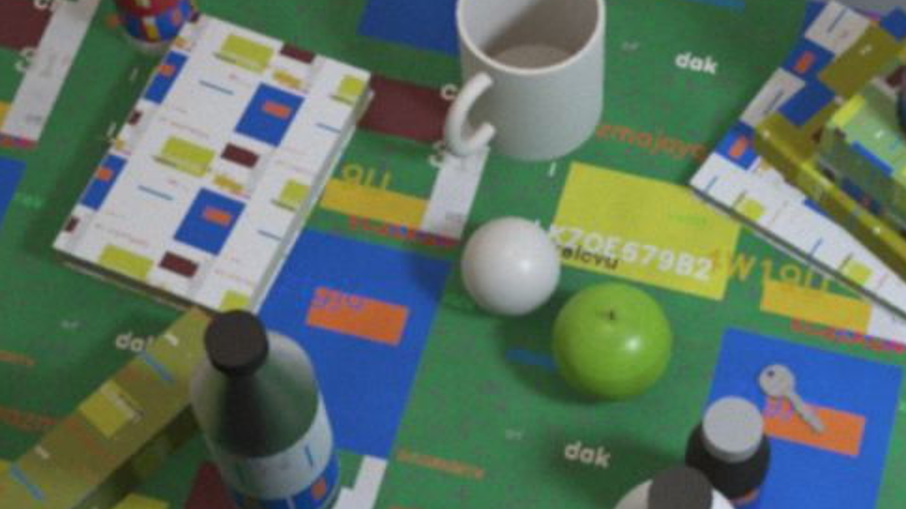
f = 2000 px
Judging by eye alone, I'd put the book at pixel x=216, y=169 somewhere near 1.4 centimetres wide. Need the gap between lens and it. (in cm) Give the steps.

Physical size ≈ 12.5 cm
Endpoints: (127, 122), (306, 217)
Size in the image = √((306 − 127)² + (217 − 122)²) = 203 px
Distance = focal length × physical size / size in the image = 2000 × 12.5 / 203 = 123.2 cm
